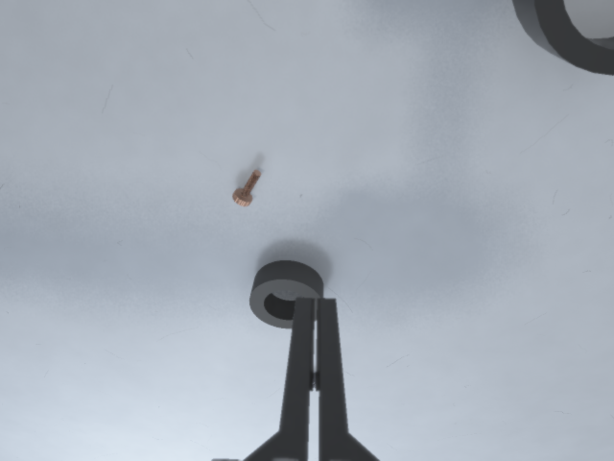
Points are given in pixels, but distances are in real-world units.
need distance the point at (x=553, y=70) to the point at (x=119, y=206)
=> about 25.6 cm
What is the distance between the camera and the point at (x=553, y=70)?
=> about 17.5 cm
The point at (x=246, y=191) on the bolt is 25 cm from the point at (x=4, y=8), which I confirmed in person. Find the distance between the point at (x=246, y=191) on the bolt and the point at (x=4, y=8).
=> 25 cm
